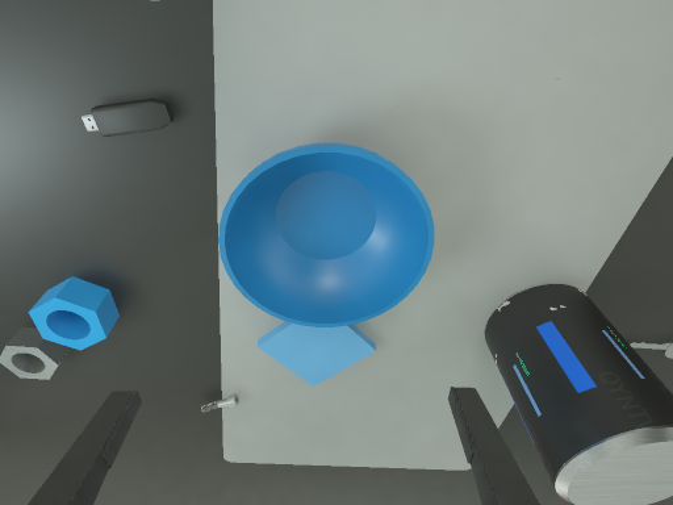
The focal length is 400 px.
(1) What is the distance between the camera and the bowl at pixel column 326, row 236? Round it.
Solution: Along the camera's viewing axis, the bowl at pixel column 326, row 236 is 23 cm out.
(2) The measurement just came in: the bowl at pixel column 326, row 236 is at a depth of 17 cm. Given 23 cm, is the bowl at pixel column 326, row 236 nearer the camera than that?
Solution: yes
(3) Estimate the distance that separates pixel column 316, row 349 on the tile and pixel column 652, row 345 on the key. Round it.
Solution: A string stretched from pixel column 316, row 349 on the tile to pixel column 652, row 345 on the key would measure 19 cm.
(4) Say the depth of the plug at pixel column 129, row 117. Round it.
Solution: The plug at pixel column 129, row 117 is at a depth of 14 cm.
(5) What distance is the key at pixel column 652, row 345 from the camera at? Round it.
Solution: The distance between the lens and the key at pixel column 652, row 345 is 22 cm.
